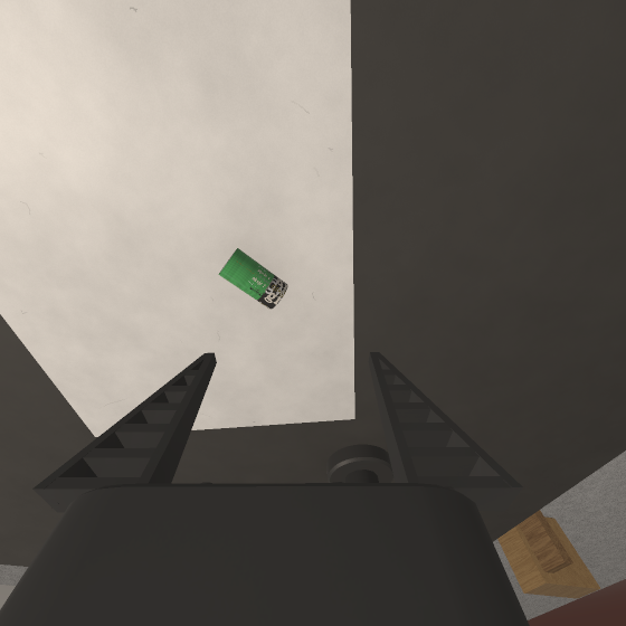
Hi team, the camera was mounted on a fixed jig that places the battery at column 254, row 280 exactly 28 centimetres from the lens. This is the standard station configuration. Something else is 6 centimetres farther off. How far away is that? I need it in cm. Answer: 34 centimetres
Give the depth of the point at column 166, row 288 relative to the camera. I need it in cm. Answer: Around 31.9 centimetres
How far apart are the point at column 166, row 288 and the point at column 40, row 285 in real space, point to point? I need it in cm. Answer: Around 13.7 centimetres
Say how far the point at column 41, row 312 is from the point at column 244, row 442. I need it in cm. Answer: Around 32.5 centimetres
